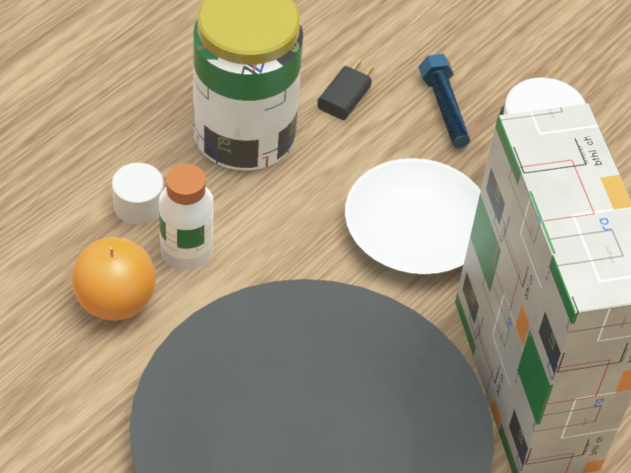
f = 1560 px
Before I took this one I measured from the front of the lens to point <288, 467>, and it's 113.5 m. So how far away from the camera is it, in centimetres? It looks closer to 113.5 centimetres, so I'd double-check that 113.5 m.
